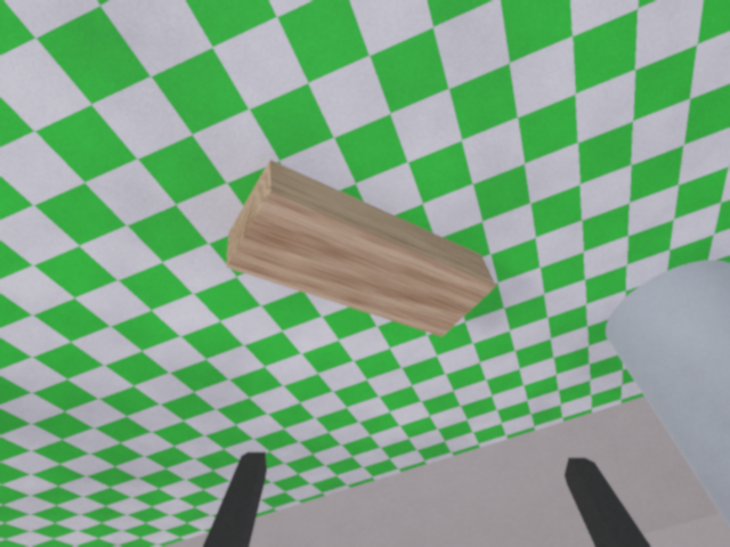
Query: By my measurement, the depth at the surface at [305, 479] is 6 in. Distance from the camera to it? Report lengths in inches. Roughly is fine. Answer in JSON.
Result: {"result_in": 6}
